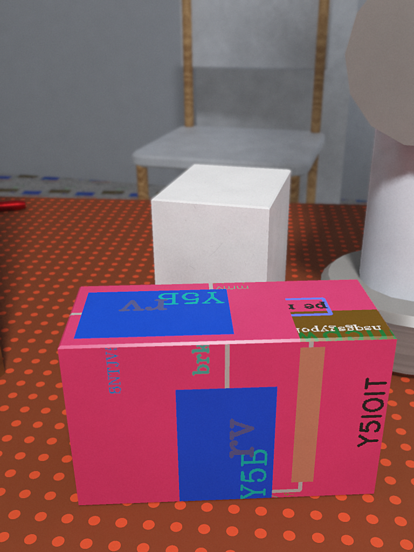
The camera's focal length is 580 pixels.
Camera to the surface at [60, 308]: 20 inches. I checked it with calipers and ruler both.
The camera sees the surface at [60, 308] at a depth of 20 inches.
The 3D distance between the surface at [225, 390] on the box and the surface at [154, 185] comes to 145.7 inches.
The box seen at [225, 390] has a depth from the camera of 10.9 inches.
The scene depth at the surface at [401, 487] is 12.4 inches.
